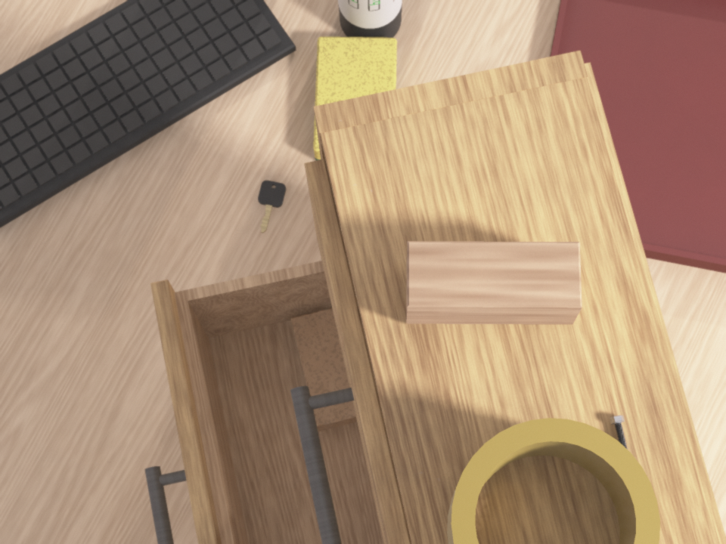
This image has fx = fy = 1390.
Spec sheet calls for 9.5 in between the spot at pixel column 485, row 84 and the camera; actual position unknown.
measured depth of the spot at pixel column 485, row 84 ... 30.2 in
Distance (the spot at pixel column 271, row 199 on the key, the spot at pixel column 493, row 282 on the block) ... 24.1 in
